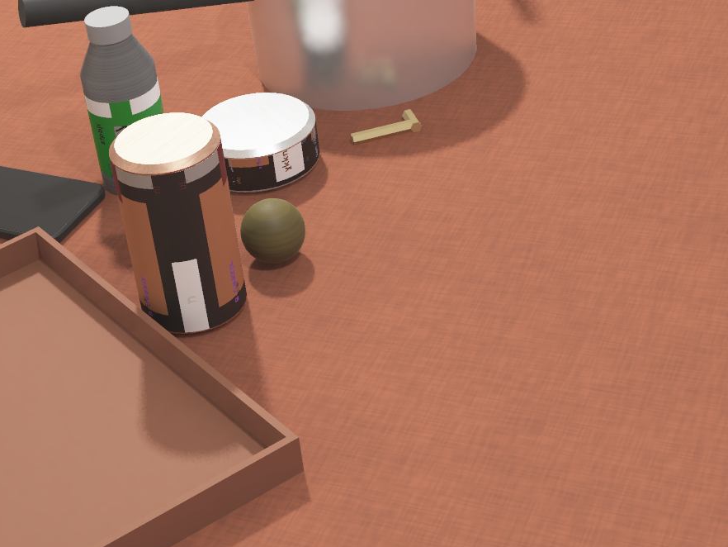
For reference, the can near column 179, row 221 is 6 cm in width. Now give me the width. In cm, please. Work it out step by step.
Real size ≈ 6.0 cm (your figure)
There's nothing to calculate: the width is 6.0 cm.
